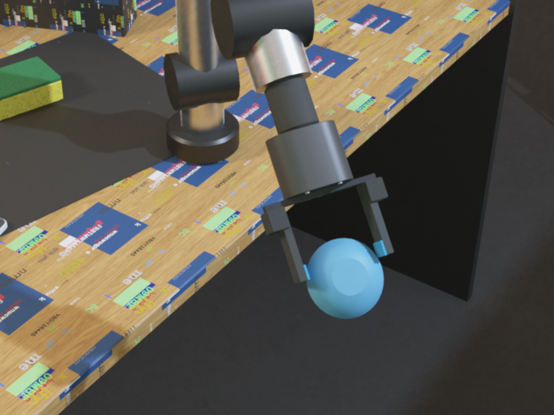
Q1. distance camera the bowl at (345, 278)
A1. 106.7 cm

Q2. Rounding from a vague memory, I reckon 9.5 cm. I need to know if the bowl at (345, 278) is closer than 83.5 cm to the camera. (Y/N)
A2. N

